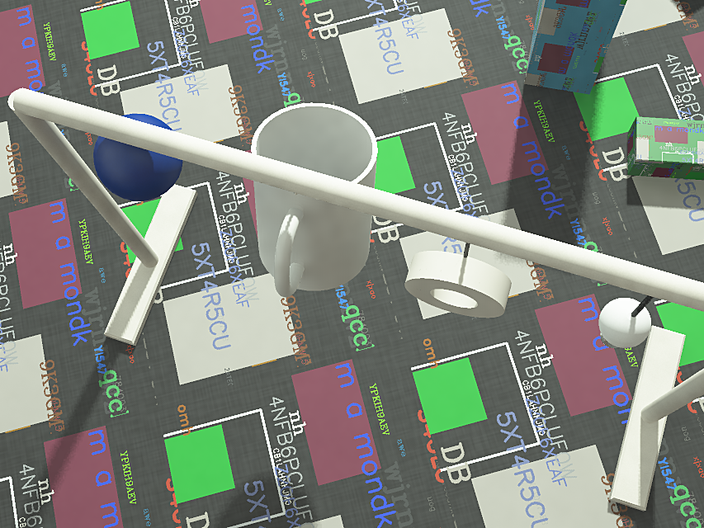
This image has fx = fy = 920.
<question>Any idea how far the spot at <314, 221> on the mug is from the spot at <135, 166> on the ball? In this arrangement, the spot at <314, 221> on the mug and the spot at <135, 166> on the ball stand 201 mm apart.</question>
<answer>201 mm</answer>
